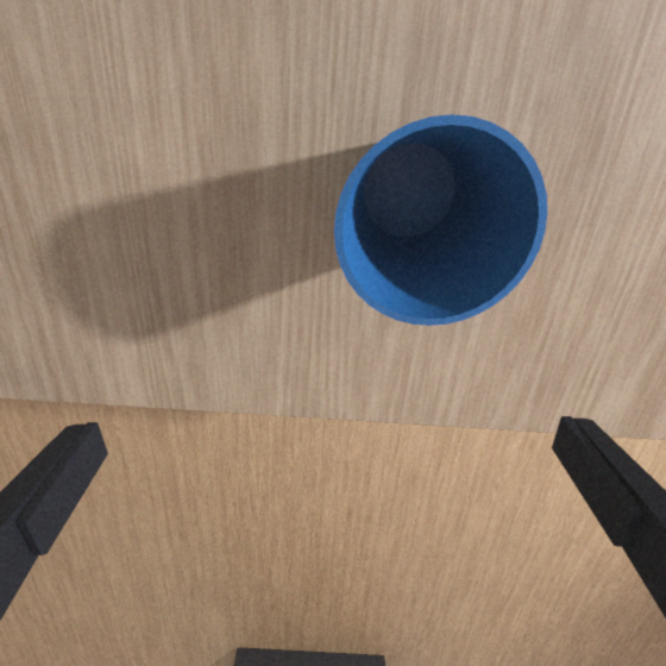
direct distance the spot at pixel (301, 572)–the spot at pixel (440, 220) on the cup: 144 centimeters
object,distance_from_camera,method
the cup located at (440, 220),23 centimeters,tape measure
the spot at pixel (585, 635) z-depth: 151.1 centimeters
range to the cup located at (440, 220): 23 centimeters
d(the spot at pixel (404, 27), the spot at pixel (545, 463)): 118.6 centimeters
